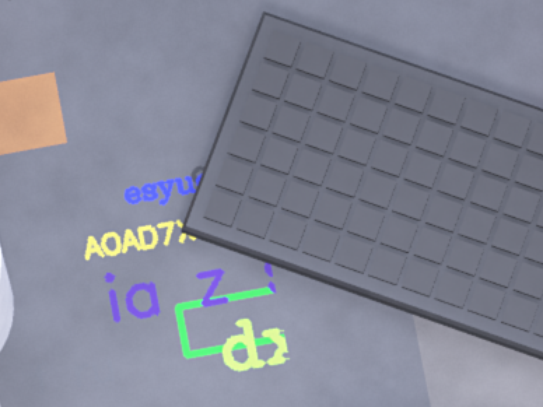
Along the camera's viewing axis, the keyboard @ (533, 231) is 9.8 ft out.
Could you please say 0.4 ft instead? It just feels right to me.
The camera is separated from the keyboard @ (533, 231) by 9.8 ft.
